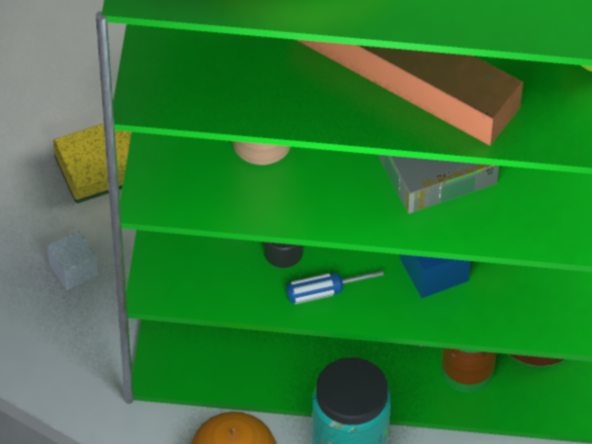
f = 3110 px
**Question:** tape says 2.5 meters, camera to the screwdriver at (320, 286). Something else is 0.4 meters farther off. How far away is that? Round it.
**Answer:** 2.9 meters

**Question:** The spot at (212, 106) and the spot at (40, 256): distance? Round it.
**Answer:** 0.4 meters

